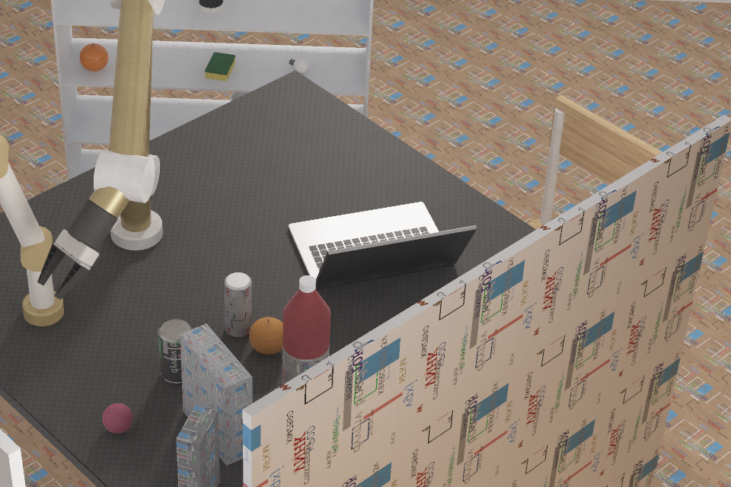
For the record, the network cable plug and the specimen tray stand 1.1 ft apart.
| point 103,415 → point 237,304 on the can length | 1.2 ft |
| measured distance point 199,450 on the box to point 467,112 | 9.3 ft |
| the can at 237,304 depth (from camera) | 11 ft |
